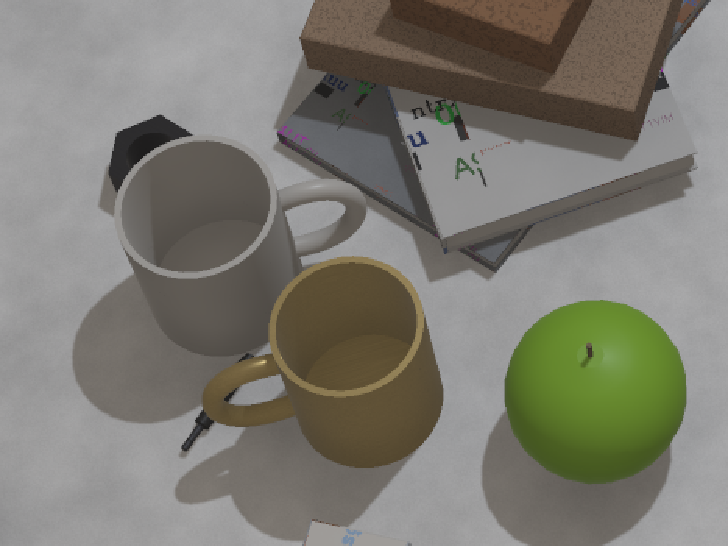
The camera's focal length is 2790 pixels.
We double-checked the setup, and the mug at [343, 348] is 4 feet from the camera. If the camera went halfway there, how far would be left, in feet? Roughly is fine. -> 2 feet
